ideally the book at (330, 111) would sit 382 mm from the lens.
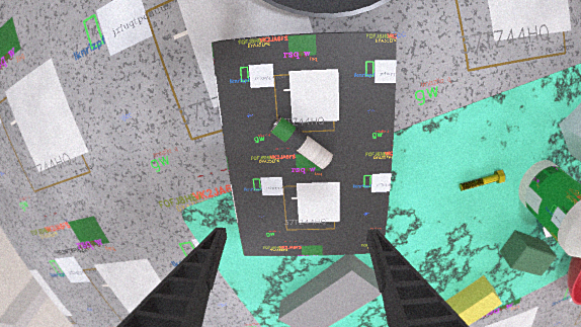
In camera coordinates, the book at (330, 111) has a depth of 245 mm.
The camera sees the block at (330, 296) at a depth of 320 mm.
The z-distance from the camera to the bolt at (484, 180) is 276 mm.
